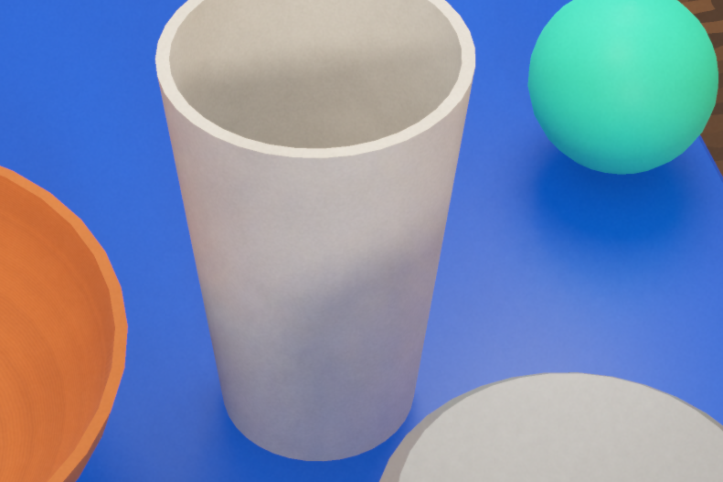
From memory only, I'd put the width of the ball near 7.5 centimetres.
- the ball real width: 5.3 centimetres
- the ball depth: 54.8 centimetres
